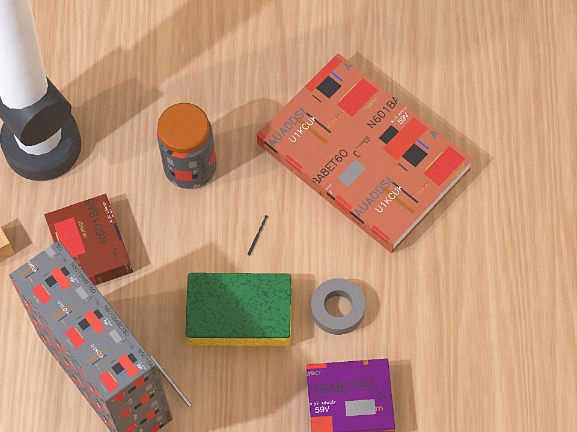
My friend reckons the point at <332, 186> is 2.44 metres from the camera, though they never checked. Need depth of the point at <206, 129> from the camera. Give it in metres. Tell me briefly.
Estimated at 1.83 metres.
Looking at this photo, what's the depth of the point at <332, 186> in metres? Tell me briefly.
Somewhere near 1.89 metres.
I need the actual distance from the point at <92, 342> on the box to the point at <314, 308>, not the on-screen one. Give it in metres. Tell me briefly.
Roughly 0.3 metres.
